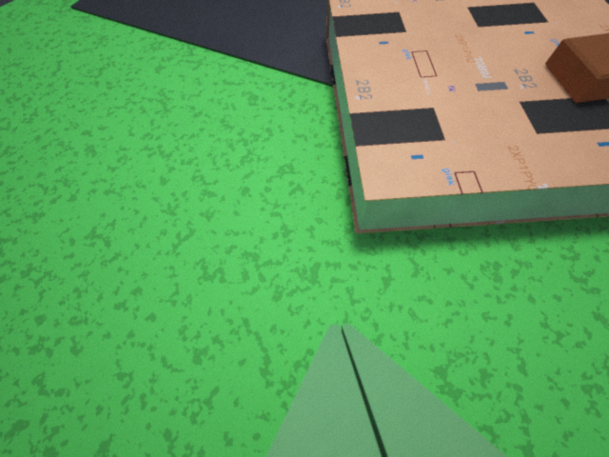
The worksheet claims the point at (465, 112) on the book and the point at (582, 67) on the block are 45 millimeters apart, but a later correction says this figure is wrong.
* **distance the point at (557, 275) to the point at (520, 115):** 77 millimeters.
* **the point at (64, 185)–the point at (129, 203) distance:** 45 millimeters.
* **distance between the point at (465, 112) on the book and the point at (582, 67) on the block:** 53 millimeters.
